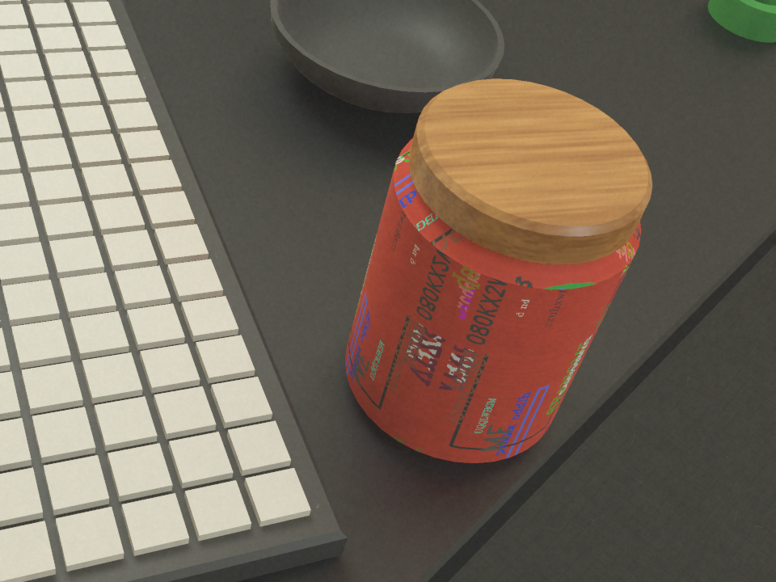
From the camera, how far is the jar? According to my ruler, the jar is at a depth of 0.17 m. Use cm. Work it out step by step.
Depth = 17.0 cm (given)
Answer: 17.0 cm
